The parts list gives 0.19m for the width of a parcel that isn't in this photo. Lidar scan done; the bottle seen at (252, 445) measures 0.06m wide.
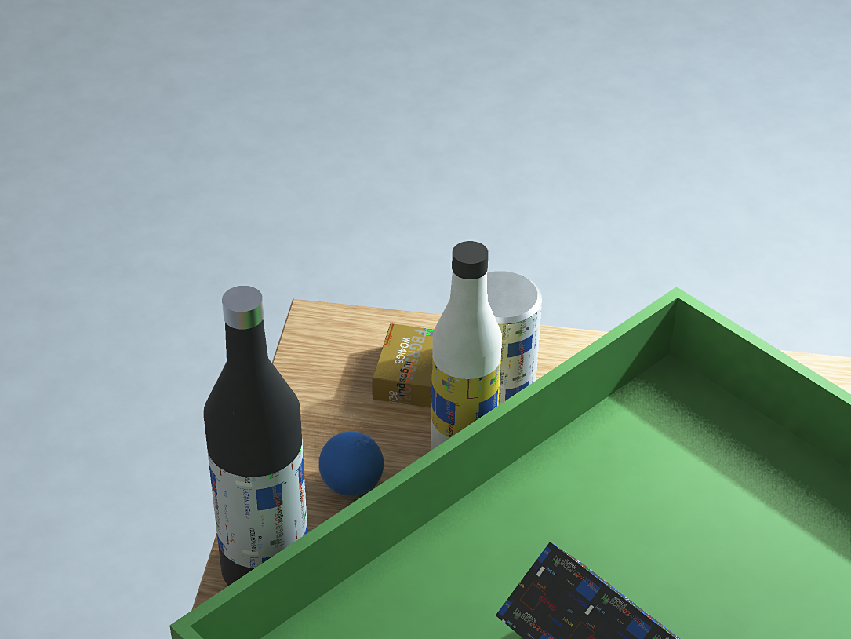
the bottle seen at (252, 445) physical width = 0.06m
